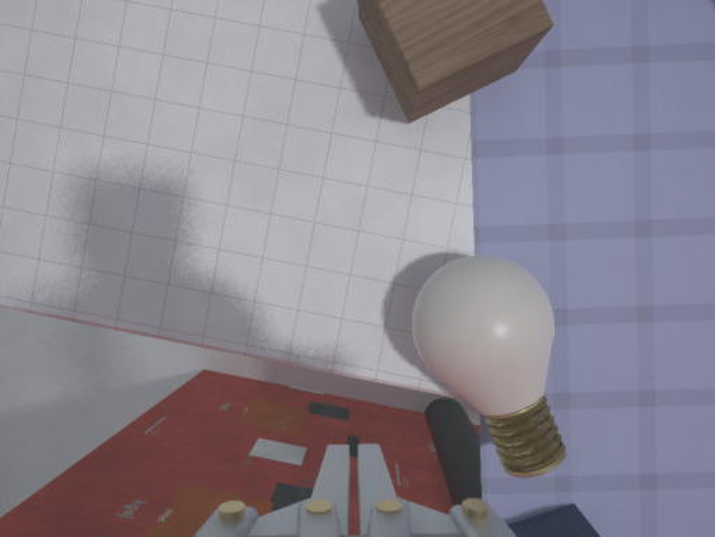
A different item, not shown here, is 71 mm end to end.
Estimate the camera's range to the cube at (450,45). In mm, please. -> Around 183 mm.
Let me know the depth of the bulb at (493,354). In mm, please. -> Around 184 mm.
